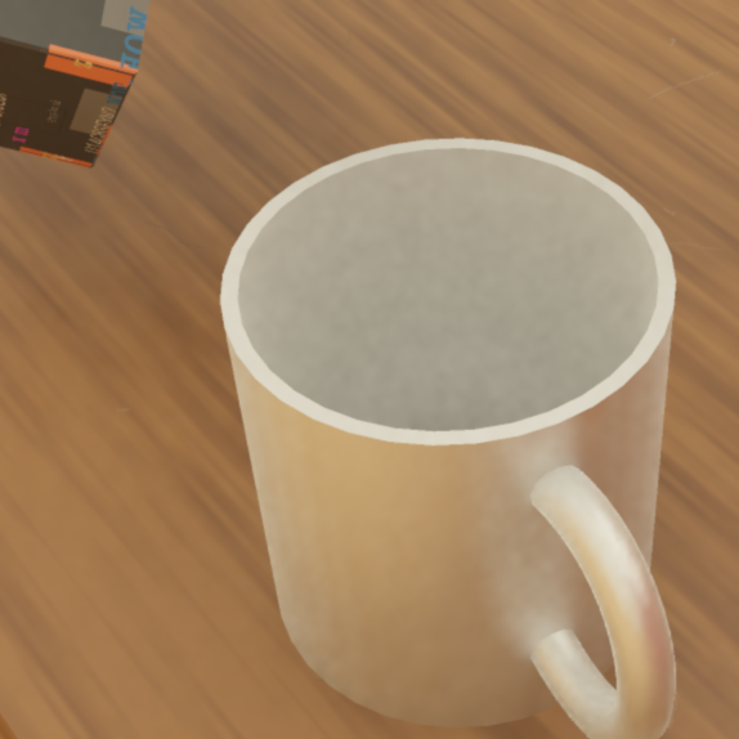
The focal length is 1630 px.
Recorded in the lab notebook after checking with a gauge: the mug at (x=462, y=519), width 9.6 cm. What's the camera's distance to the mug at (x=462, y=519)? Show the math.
Actual span = 9.6 cm (given)
Opposite edges: (249, 446), (661, 446)
Apparent span = 661 − 249 = 412 px
Depth = focal length × actual span ÷ apparent span = 1630 × 9.6 ÷ 412 = 38.0 cm
